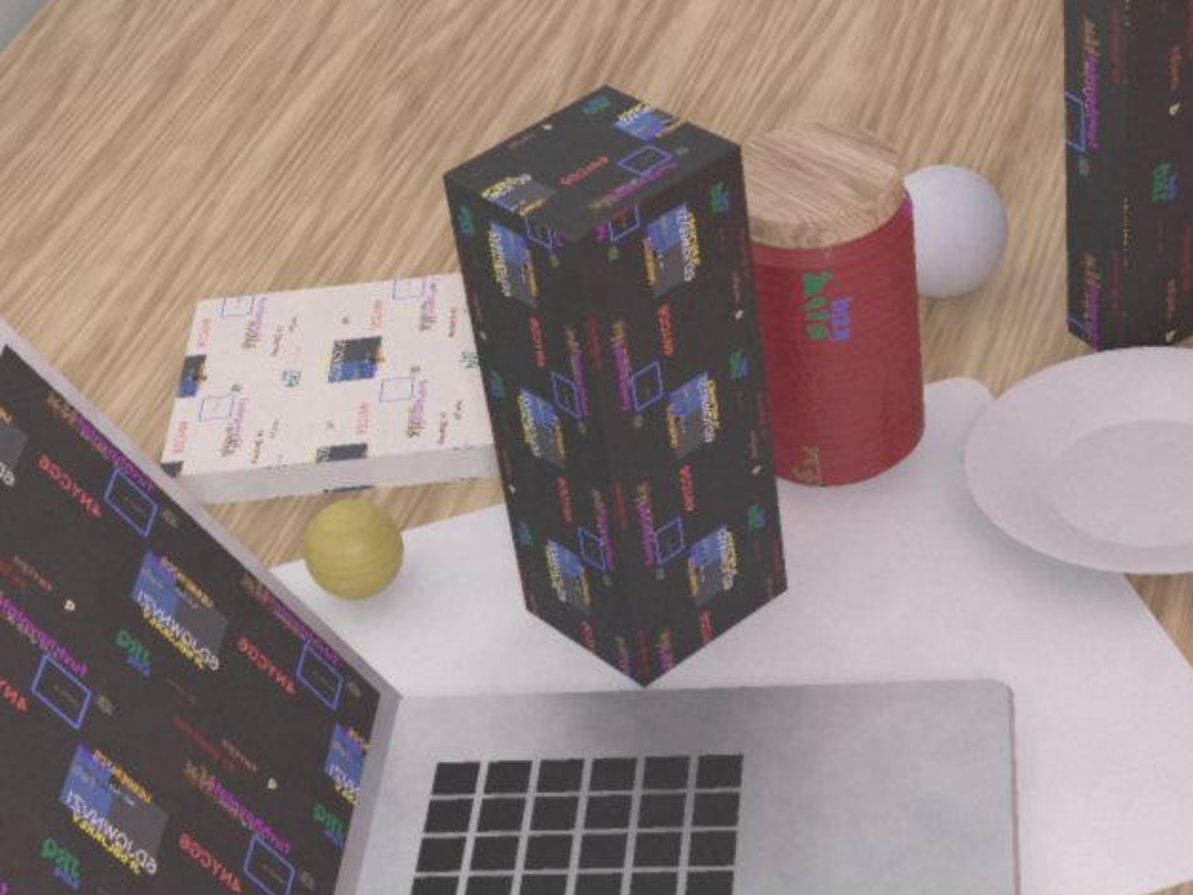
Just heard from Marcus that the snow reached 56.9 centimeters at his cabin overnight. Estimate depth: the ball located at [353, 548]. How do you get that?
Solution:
Actual span ≈ 3.8 cm
Endpoints: (304, 548), (403, 548)
Span in pixels = 403 − 304 = 99 px
Focal length ≈ 2600 px
Depth = focal length × actual span / span in pixels = 2600 × 3.8 / 99 = 99.8 cm
